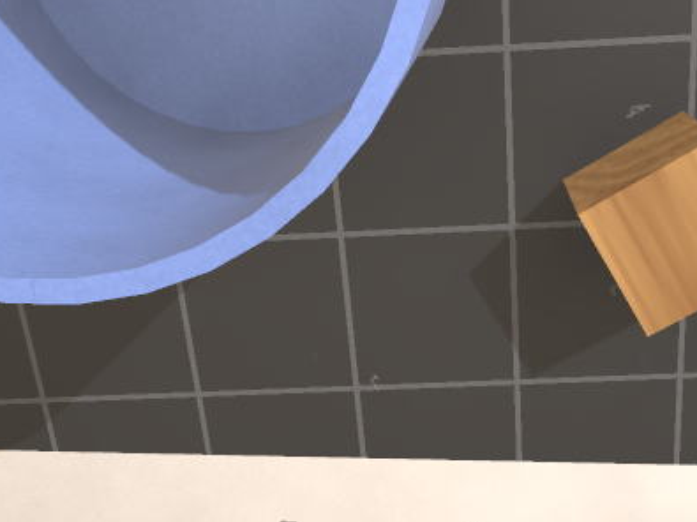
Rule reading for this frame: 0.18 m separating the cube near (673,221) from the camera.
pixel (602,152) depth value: 0.21 m
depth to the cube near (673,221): 0.18 m
